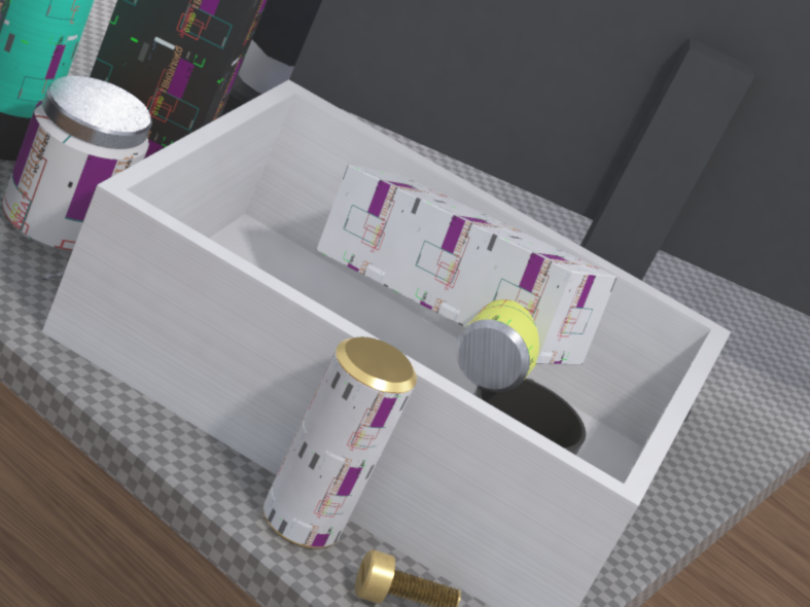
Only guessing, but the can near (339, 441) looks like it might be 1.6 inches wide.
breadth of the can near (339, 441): 2 inches
